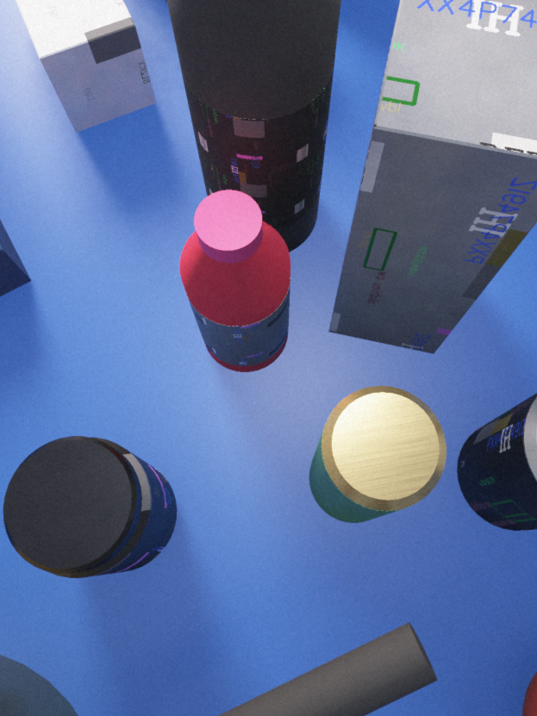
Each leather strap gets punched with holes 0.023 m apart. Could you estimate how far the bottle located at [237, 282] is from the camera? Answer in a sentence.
Along the camera's viewing axis, the bottle located at [237, 282] is 0.3 m out.
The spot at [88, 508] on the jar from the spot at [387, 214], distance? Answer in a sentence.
As the crow flies, the spot at [88, 508] on the jar to the spot at [387, 214] is 0.18 m.
